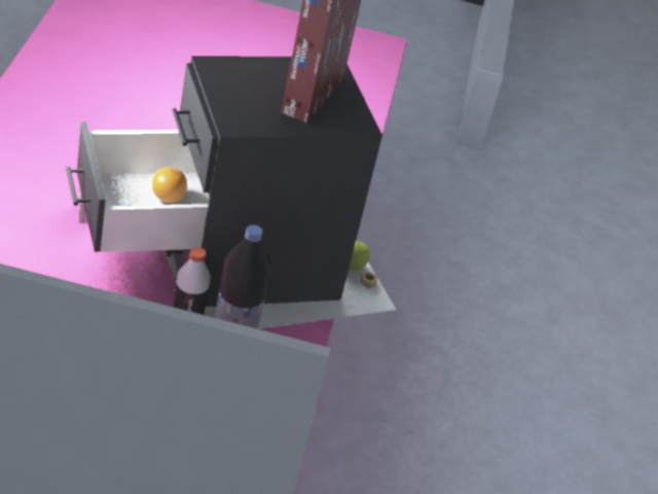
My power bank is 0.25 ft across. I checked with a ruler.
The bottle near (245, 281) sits 8.6 ft from the camera.
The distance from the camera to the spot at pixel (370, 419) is 12 ft.
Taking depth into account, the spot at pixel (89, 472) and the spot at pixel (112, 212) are 1.9 ft apart.
